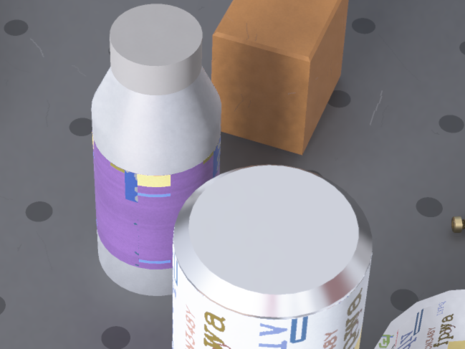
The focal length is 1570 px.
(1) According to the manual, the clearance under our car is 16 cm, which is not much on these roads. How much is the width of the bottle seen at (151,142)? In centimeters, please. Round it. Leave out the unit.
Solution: 4
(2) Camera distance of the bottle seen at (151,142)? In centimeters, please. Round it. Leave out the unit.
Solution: 51
